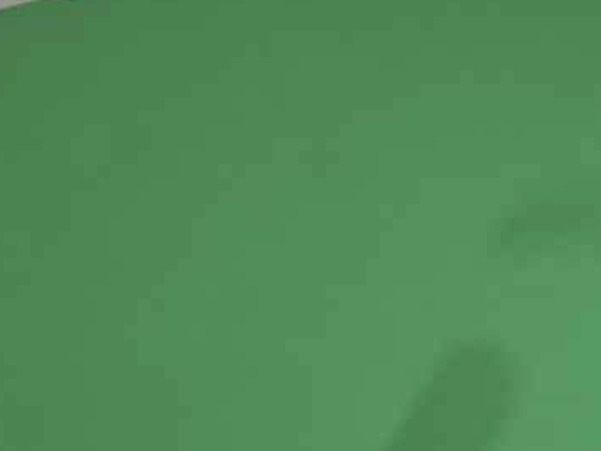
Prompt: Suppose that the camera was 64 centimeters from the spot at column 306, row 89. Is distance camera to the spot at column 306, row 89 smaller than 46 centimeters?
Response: No.

